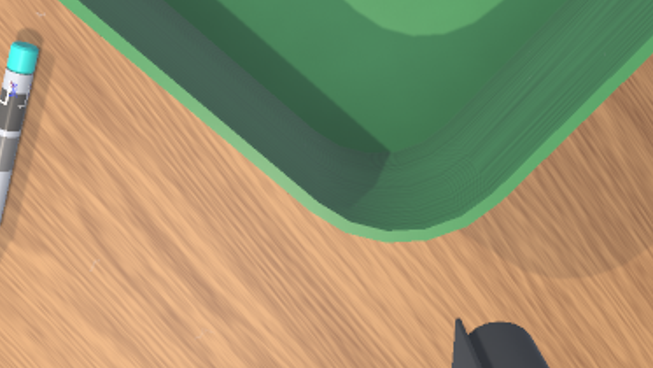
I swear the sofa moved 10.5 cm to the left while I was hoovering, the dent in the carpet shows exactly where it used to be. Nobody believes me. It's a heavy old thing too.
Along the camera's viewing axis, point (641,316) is 37.5 cm out.
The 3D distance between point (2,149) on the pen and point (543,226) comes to 23.5 cm.
